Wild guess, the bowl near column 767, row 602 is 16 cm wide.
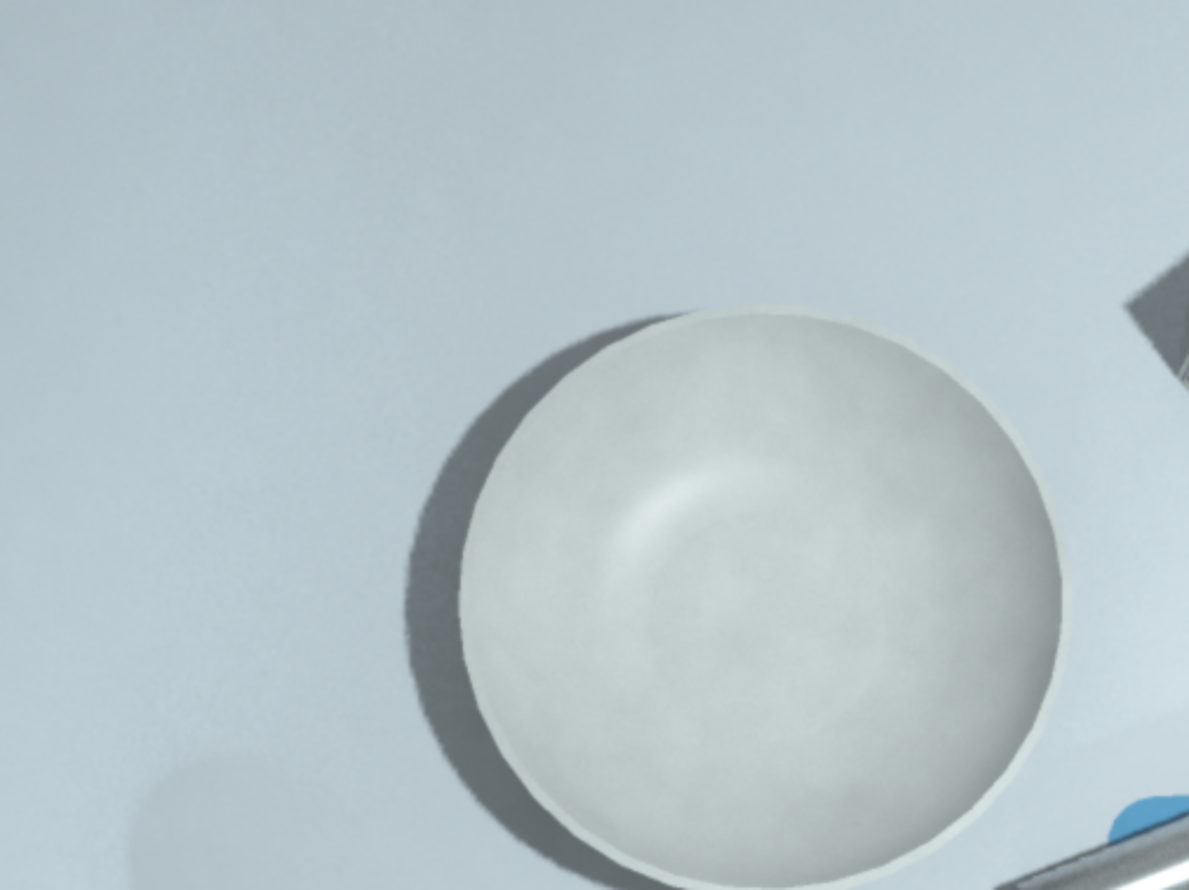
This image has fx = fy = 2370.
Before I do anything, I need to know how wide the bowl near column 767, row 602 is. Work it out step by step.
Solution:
Distance ~ 67.1 cm
Edges: (494, 738), (1036, 467)
Size in the image = sqrt((1036 - 494)**2 + (738 - 467)**2) = 606 px
True size = distance * size in the image / focal length = 67.1 * 606 / 2370 = 17.2 cm
